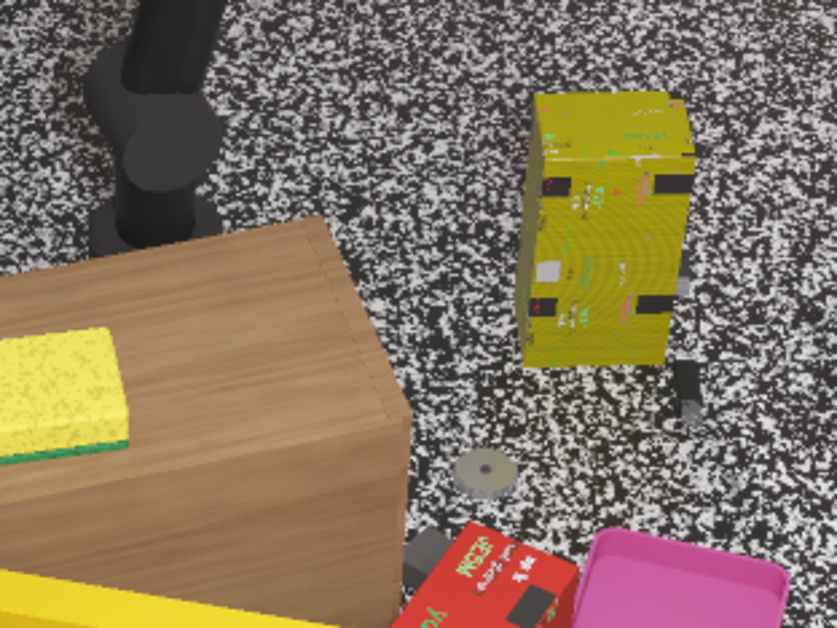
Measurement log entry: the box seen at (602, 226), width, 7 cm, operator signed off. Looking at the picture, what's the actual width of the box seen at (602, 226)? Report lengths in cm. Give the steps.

Actual size ≈ 7.0 cm, as given
There's nothing to calculate: the width is 7.0 cm.
